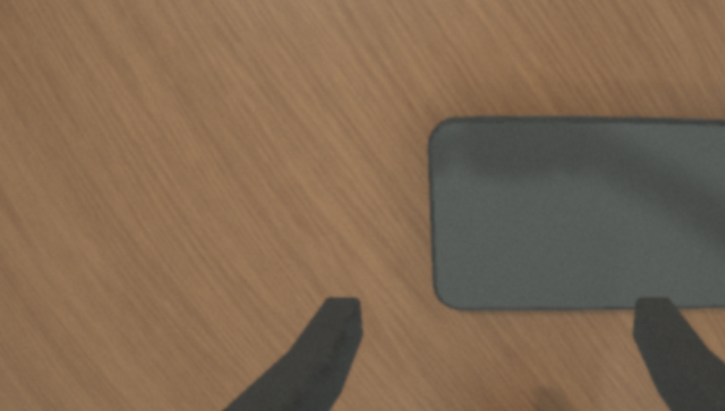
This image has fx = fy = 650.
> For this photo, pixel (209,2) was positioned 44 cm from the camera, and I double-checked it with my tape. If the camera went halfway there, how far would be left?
22 cm
